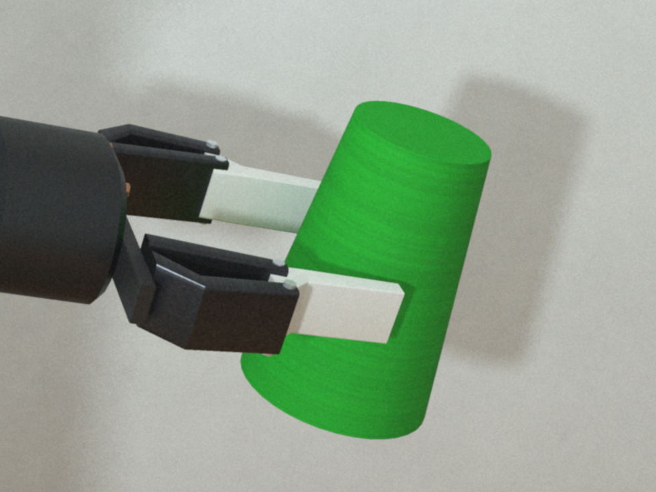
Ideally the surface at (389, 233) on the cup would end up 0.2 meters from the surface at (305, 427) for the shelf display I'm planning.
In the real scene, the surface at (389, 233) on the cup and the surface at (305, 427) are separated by 0.329 meters, point to point.
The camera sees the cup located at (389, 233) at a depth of 0.643 meters.
